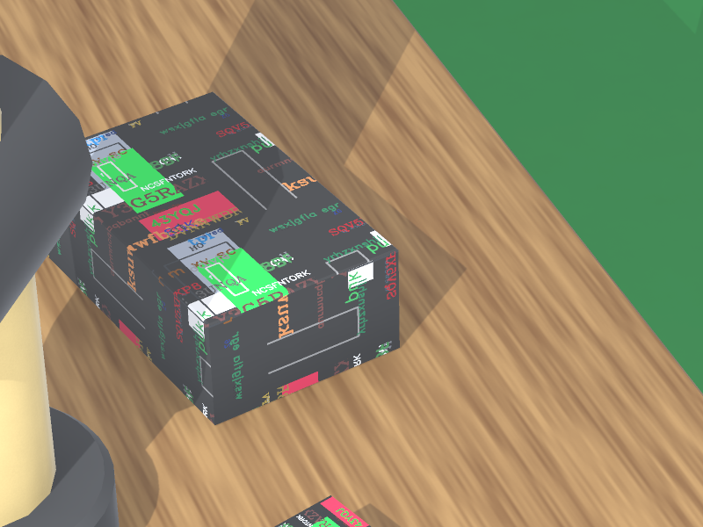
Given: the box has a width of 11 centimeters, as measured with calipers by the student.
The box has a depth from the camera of 121 centimeters.
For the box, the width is 11 centimeters.
